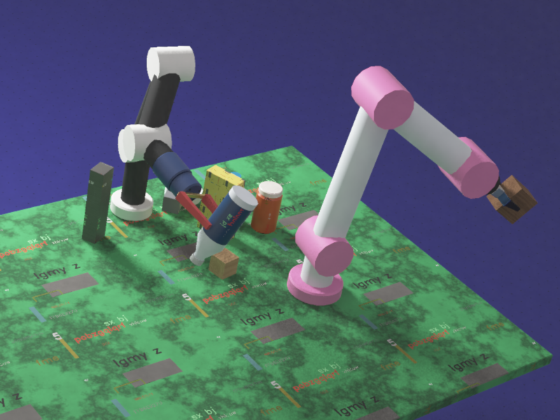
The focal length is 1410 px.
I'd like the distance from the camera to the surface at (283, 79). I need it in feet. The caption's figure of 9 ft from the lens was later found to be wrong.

19.5 ft

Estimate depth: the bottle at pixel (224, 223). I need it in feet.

9.9 ft

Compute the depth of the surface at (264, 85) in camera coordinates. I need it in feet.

19.3 ft

